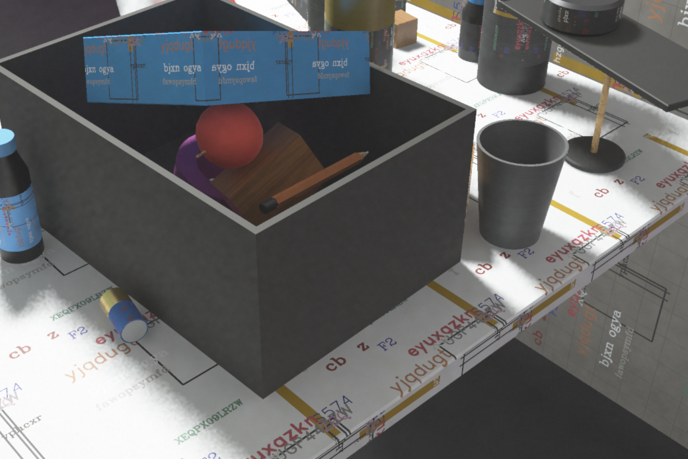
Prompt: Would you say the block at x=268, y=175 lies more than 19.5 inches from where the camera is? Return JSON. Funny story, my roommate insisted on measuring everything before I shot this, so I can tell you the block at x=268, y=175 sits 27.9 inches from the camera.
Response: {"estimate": true}

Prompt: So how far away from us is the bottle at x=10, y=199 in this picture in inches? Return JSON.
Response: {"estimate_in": 29.3}

